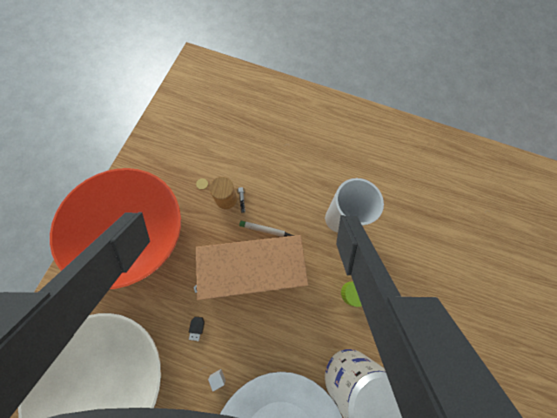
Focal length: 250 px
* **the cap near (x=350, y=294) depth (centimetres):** 37.4
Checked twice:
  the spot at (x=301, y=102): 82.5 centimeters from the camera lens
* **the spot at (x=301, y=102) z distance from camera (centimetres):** 82.5
